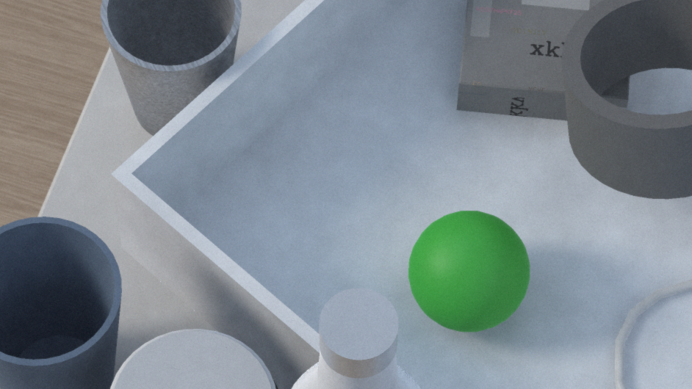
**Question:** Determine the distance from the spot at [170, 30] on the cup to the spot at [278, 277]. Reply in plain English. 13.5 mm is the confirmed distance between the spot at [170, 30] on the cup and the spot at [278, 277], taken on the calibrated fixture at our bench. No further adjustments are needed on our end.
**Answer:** 13.5 mm can't be right. It looks like about 13.5 cm.

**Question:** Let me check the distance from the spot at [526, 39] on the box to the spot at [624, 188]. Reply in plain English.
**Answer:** About 10.6 cm.

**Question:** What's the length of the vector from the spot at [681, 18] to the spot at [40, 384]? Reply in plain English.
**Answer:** approx 35 cm

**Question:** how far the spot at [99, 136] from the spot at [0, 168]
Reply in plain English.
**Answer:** Approximately 73 cm.

